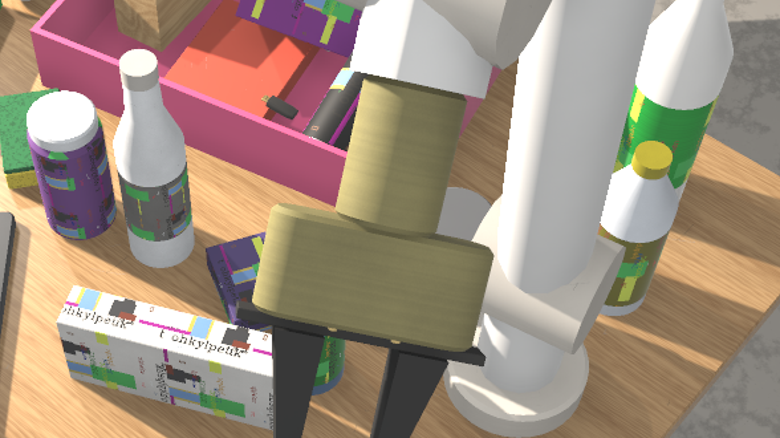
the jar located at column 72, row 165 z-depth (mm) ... 1174
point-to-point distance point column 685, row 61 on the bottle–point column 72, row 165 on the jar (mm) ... 520
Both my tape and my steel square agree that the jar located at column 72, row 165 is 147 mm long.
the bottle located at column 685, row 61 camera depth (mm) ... 1173
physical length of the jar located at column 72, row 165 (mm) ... 147
